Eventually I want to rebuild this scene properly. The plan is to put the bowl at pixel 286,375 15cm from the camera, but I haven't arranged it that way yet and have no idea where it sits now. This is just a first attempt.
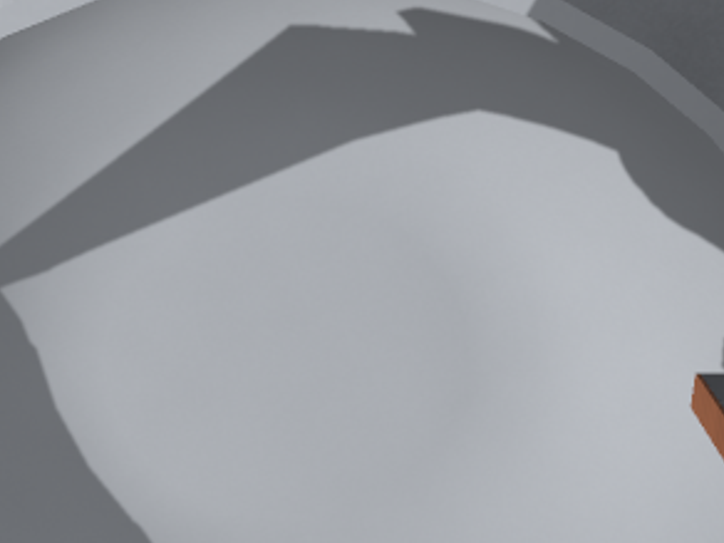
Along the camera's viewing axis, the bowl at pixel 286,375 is 17.5cm out.
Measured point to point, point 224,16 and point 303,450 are 7.8cm apart.
